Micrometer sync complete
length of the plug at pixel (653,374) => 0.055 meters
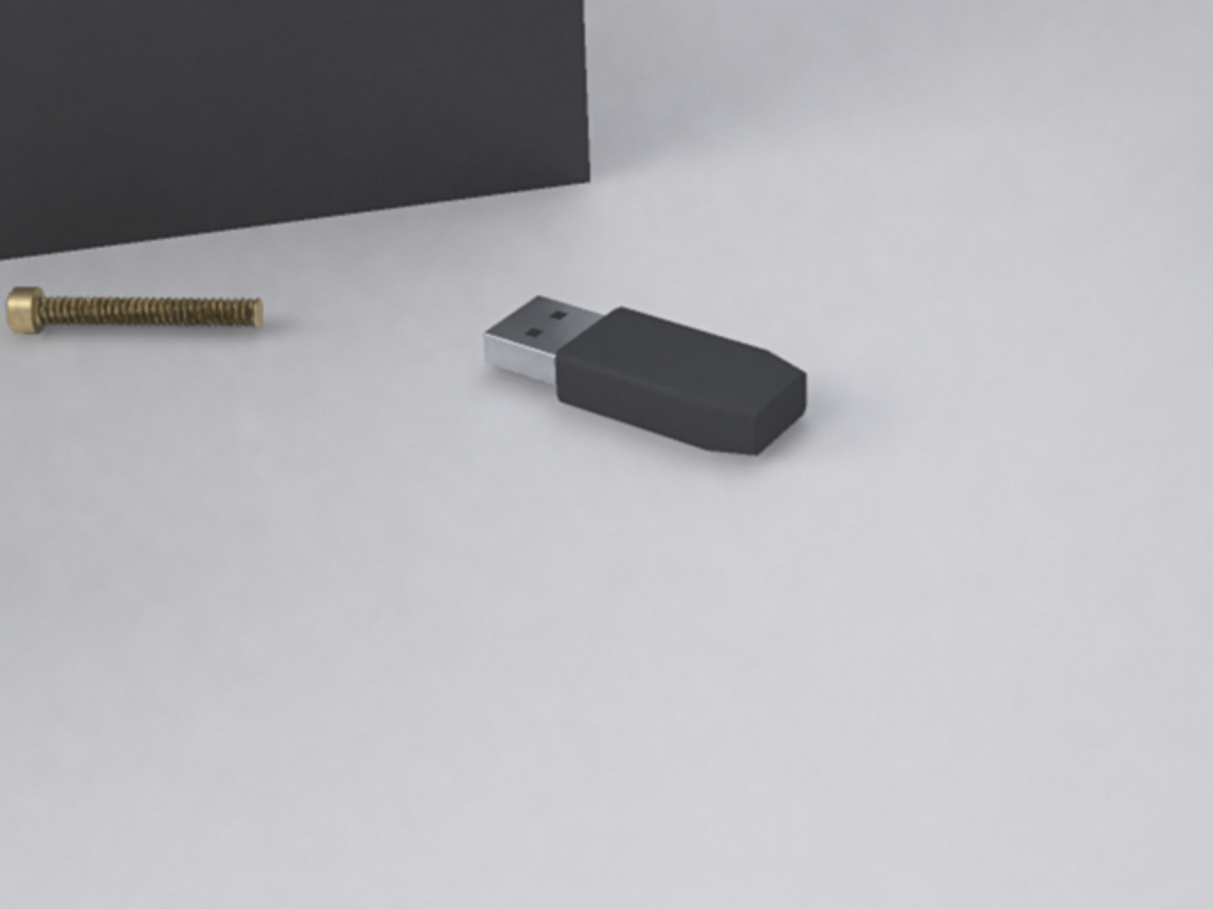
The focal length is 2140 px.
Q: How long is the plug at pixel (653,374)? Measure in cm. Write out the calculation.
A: True span: about 5.5 cm (as stated)
There's nothing to calculate: the length is 5.5 cm.
